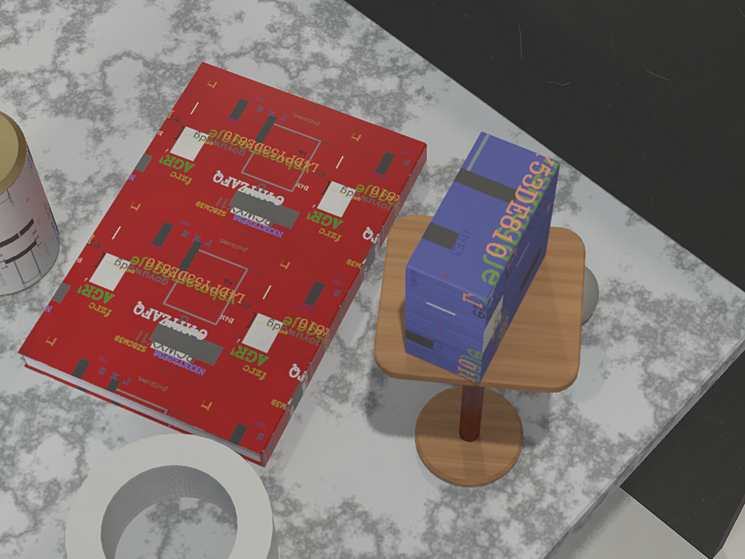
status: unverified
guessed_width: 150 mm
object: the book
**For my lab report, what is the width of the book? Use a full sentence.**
The physical width of the book comes out to 171 mm.

